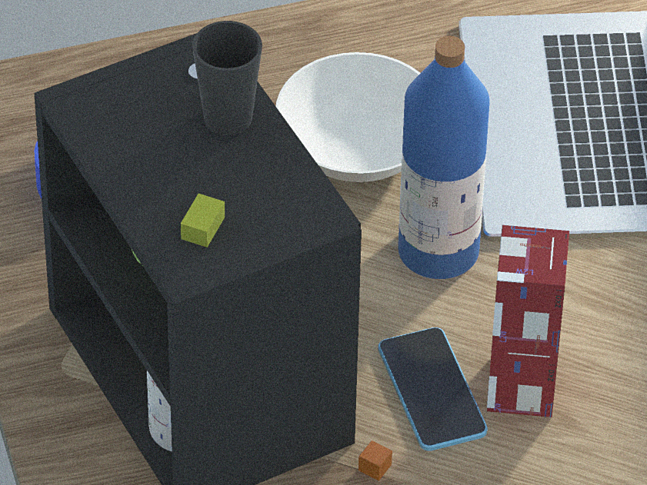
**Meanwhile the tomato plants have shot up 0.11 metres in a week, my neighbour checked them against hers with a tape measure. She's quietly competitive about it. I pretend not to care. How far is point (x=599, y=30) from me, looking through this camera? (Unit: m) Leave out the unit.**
3.98

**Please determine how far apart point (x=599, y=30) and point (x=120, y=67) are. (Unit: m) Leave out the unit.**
0.72

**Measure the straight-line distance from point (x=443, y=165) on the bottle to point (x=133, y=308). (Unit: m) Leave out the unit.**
0.37

